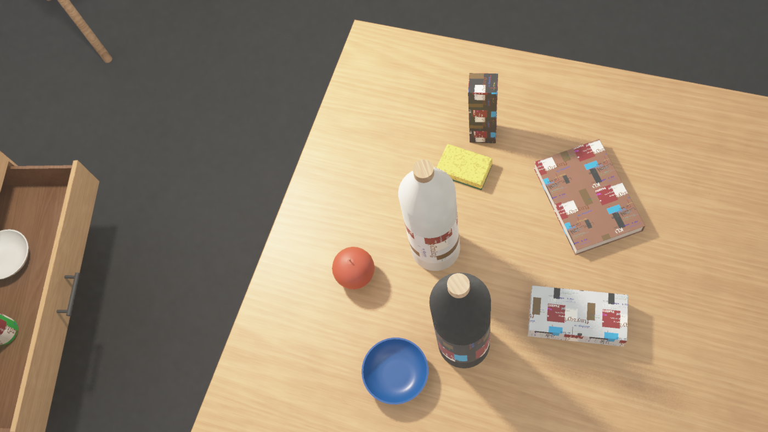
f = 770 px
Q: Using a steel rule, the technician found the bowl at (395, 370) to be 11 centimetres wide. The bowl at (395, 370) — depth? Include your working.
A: True span = 11.0 cm (given)
Edges: (361, 371), (428, 371)
Span in the image = 428 - 361 = 67 px
Distance from the camera = focal length * true span / span in the image = 770 * 11.0 / 67 = 126.4 cm
